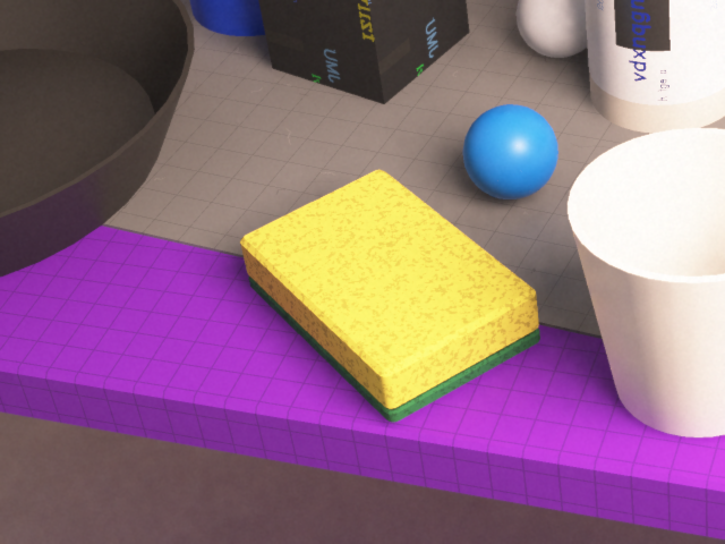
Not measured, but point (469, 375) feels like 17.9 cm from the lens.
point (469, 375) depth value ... 63.1 cm
